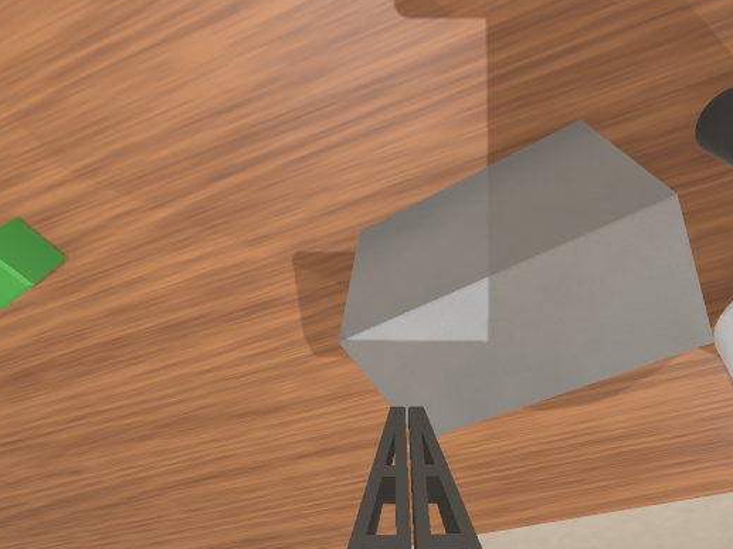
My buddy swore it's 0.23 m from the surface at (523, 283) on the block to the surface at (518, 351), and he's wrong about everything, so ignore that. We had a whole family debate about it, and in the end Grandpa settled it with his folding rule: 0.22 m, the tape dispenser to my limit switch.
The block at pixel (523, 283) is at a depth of 0.13 m.
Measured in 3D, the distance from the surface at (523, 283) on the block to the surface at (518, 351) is 0.03 m.
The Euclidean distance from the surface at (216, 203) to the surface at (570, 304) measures 0.16 m.
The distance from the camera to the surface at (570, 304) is 0.13 m.
